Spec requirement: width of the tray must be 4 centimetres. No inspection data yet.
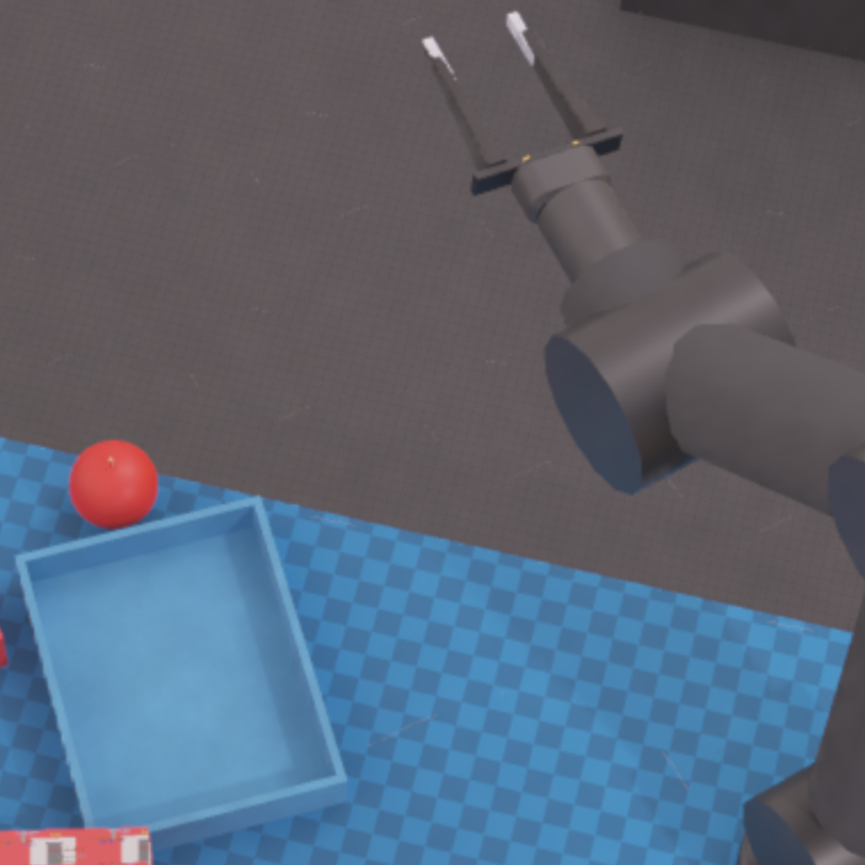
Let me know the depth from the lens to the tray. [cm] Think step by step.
Physical size ≈ 18.1 cm
Opposite edges: (56, 711), (303, 646)
Size in pixels = √((303 - 56)² + (711 - 646)²) = 255 px
Focal length ≈ 3070 px
Distance = focal length · physical size / size in pixels = 3070 · 18.1 / 255 = 217.9 cm
